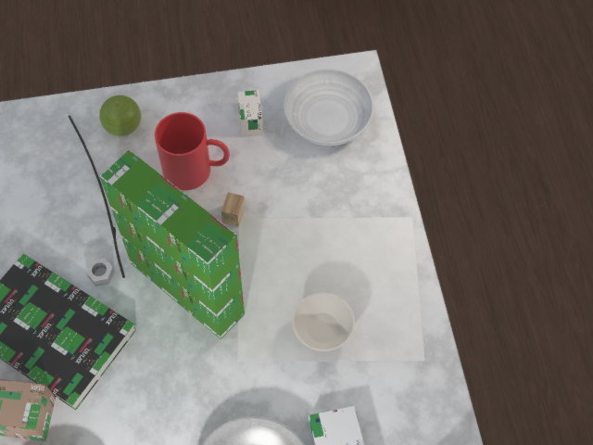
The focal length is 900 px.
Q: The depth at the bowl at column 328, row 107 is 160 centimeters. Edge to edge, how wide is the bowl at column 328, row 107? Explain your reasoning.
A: Depth: about 160.0 cm (as stated)
Edge pixels: (284, 107), (372, 107)
Size in pixels = 372 - 284 = 88 px
True size = depth * size in pixels / focal length = 160.0 * 88 / 900 = 15.6 cm
